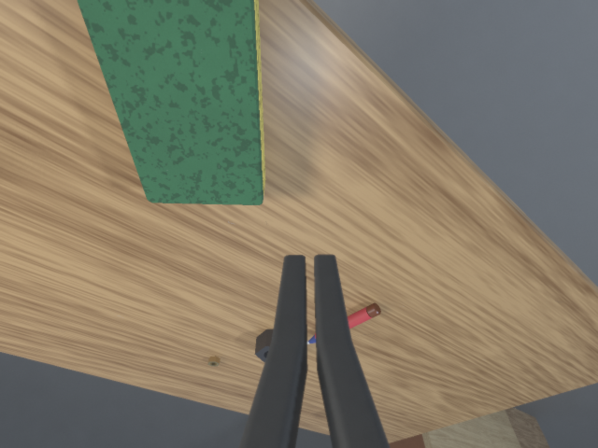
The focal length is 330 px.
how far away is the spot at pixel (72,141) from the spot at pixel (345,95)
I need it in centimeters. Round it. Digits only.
17
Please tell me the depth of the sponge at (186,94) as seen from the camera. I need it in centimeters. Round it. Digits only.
16
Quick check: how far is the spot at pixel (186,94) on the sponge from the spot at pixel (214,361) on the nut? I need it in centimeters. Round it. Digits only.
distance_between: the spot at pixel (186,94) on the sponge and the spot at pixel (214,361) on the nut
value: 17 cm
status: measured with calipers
17
